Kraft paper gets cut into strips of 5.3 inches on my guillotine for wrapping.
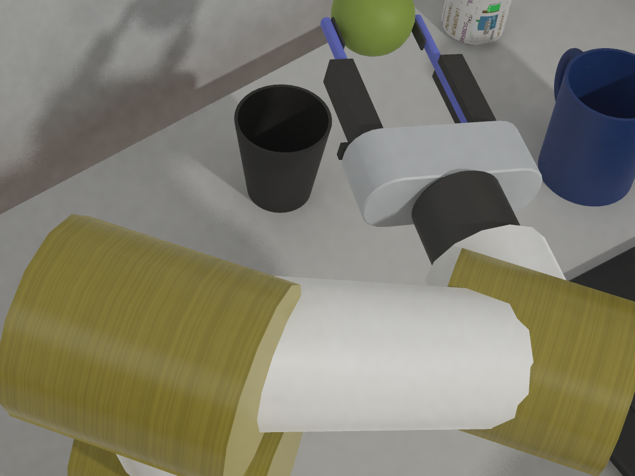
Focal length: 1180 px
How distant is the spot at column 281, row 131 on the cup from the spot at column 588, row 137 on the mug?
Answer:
10.7 inches
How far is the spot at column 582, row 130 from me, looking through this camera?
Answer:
40.5 inches
